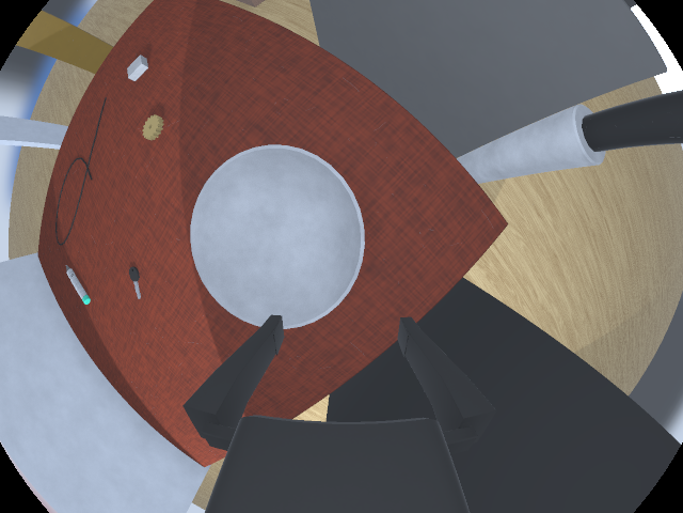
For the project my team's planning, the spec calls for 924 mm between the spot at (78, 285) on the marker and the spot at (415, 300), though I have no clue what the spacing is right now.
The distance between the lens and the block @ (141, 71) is 193 mm.
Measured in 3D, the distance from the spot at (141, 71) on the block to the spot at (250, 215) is 316 mm.
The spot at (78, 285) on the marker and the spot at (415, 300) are 576 mm apart.
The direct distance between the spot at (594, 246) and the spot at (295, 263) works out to 1749 mm.
